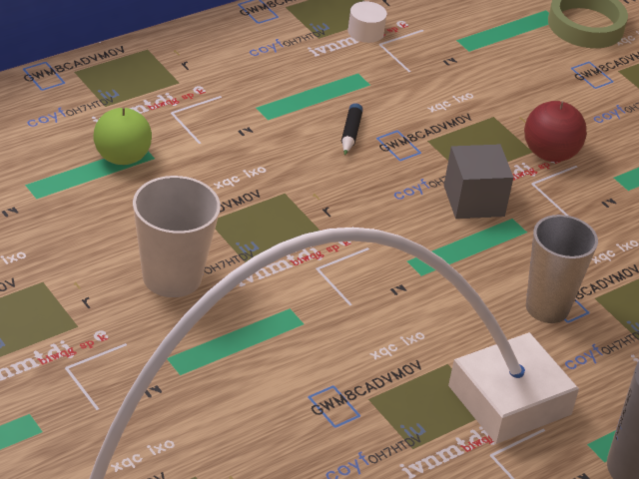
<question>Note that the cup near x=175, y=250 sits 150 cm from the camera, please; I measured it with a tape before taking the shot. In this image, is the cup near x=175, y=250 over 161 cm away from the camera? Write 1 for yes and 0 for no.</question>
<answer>0</answer>
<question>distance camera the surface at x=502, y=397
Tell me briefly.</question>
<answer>Depth: 145 cm.</answer>
